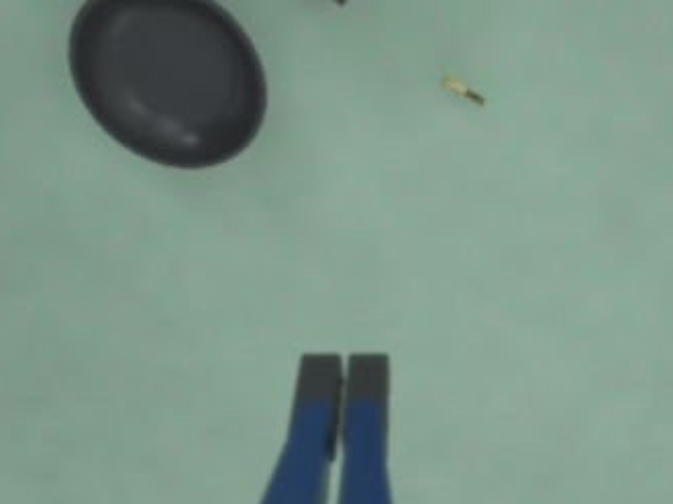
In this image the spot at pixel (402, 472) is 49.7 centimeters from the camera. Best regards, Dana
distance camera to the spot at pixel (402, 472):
49.7 centimeters
